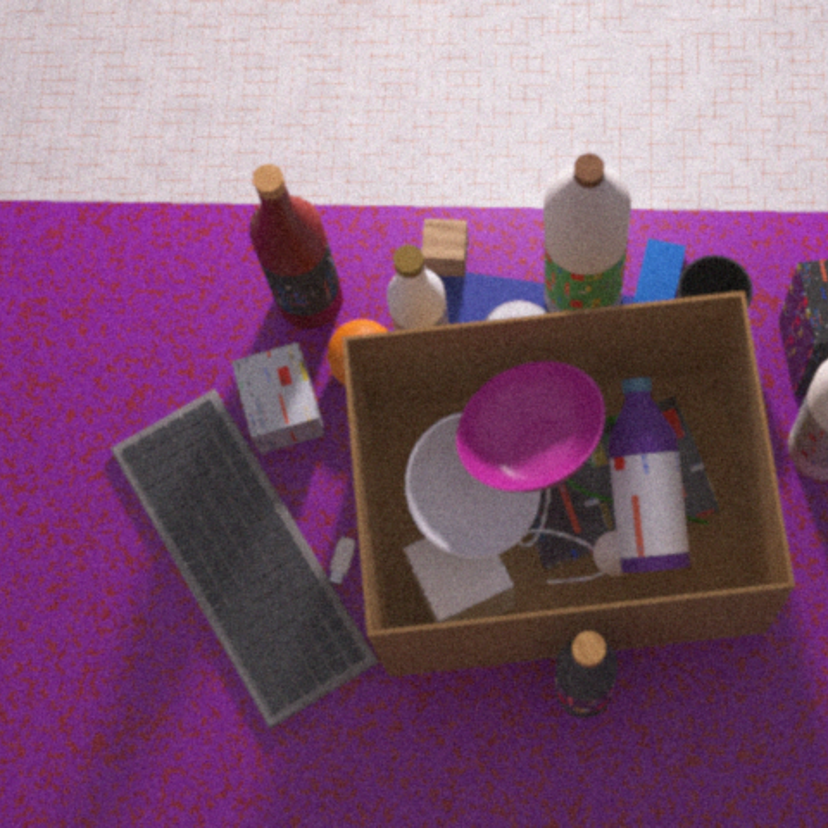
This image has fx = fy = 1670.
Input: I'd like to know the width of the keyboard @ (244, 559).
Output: 0.13 m
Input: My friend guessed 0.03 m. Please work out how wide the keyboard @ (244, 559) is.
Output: 0.13 m
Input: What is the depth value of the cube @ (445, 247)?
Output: 1.86 m
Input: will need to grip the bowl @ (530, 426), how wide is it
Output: 0.14 m
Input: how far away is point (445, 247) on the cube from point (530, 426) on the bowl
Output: 0.28 m
